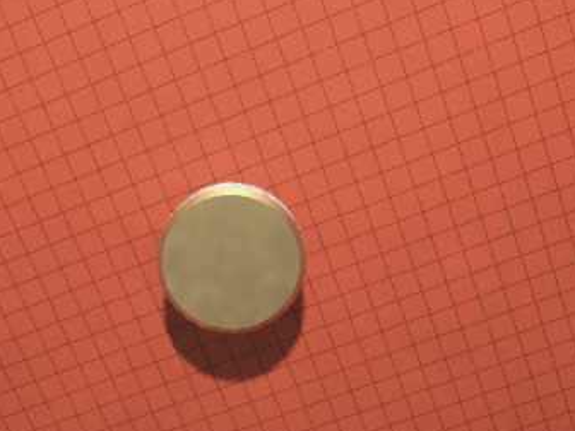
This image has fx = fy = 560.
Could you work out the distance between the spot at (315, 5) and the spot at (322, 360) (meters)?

0.215 meters.

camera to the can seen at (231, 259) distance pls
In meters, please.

0.308 meters.

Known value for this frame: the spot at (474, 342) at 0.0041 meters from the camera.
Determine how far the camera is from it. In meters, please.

It looks closer to 0.361 meters, so I'd double-check that 0.0041 meters.

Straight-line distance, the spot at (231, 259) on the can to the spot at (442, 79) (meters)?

0.161 meters.

